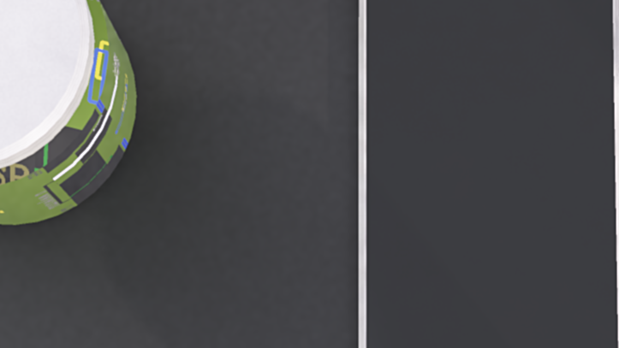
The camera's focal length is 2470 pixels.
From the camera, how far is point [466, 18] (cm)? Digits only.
69
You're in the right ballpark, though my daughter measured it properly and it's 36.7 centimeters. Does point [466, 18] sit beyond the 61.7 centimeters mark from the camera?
Nope
